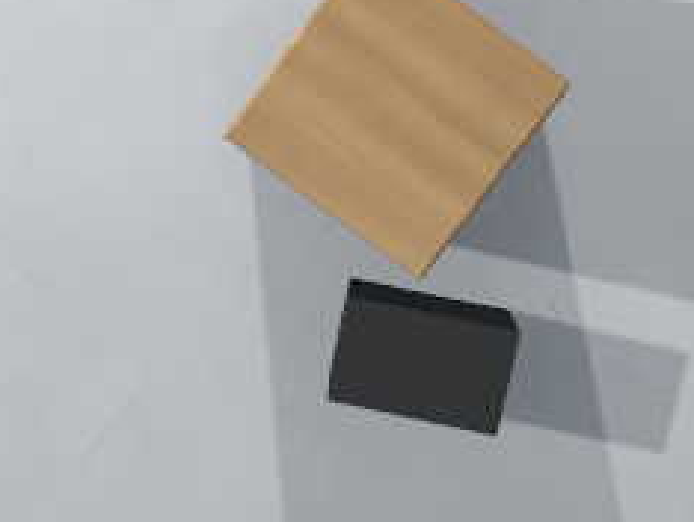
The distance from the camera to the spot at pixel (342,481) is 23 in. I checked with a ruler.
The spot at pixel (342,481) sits 23 in from the camera.
